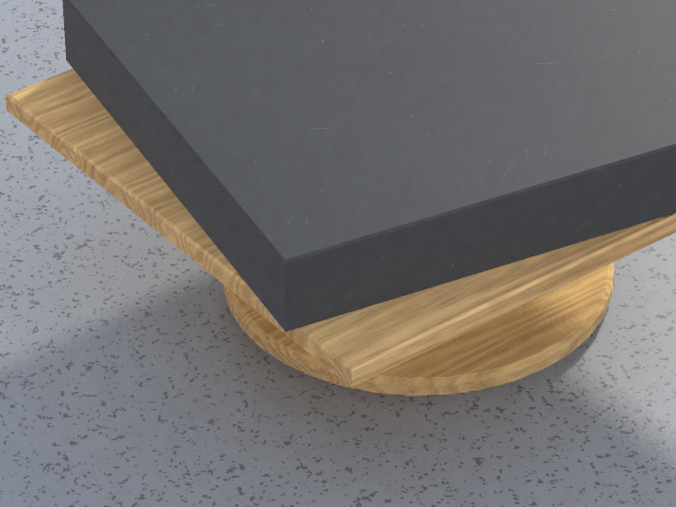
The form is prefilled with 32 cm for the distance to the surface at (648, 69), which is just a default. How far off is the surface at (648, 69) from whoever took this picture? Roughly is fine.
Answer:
116 cm.
